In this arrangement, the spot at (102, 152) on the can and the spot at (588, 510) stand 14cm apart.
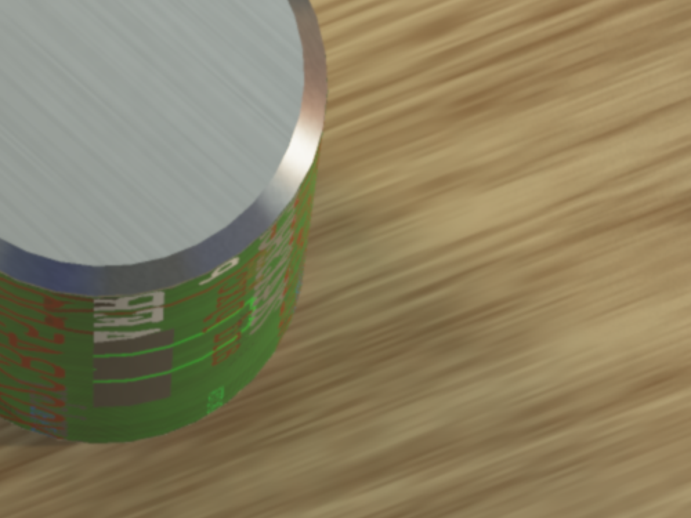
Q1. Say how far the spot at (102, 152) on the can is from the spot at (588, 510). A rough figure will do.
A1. Between the spot at (102, 152) on the can and the spot at (588, 510), the distance is 14cm.

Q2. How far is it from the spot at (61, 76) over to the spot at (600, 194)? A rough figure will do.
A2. Going straight from the spot at (61, 76) to the spot at (600, 194) covers 14cm.

